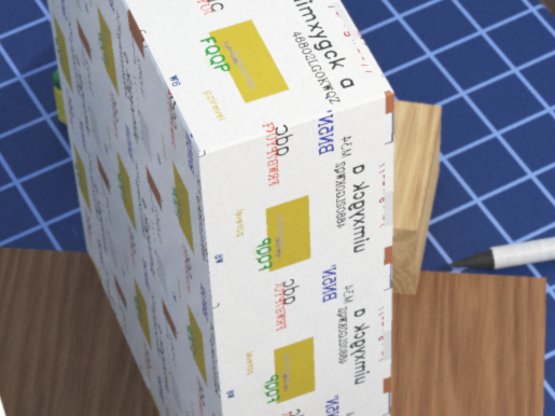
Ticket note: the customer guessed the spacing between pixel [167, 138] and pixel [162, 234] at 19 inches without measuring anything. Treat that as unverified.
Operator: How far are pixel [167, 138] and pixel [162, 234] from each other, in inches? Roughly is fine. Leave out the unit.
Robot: 3
